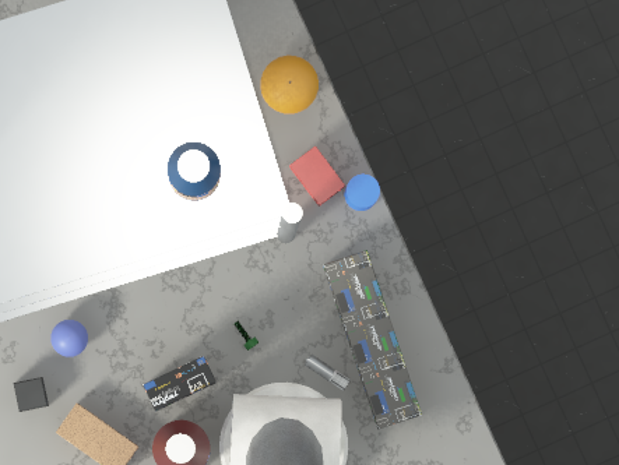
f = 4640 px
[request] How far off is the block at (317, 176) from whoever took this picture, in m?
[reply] 4.92
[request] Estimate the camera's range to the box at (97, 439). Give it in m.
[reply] 4.91
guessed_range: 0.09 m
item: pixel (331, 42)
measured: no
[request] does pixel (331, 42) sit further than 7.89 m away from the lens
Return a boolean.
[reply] false
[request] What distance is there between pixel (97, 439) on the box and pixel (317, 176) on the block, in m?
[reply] 0.36
